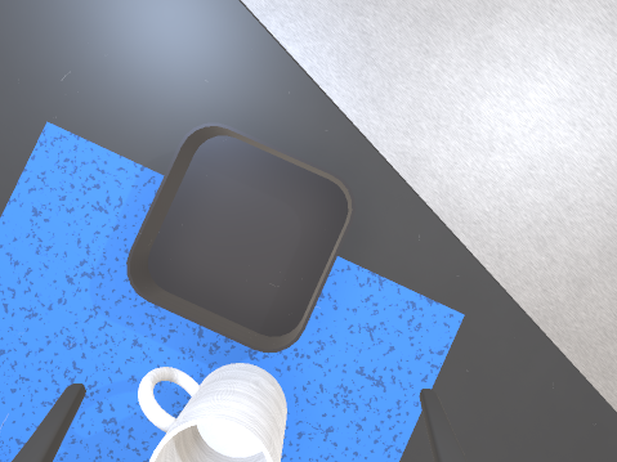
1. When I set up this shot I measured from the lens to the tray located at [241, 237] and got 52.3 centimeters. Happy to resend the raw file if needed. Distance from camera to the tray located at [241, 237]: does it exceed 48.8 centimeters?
yes
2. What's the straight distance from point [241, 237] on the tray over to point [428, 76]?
108.6 centimeters
